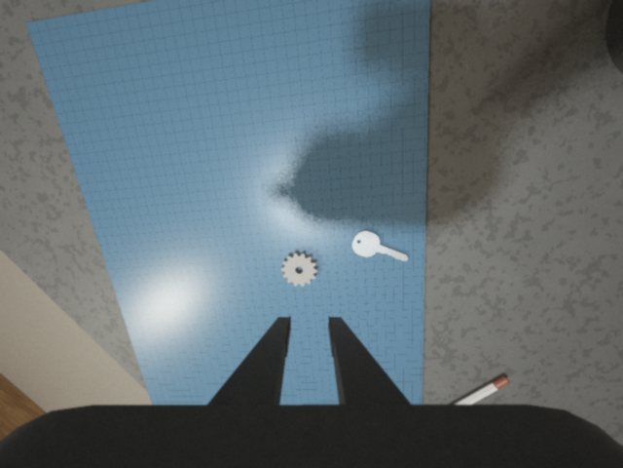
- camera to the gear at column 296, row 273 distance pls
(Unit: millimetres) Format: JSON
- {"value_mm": 245}
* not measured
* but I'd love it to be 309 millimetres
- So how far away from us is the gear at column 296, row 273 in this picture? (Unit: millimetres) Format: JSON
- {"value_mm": 245}
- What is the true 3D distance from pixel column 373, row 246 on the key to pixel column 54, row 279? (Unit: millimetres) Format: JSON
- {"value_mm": 324}
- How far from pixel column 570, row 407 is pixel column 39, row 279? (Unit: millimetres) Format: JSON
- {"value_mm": 556}
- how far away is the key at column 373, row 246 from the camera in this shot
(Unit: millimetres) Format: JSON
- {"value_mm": 236}
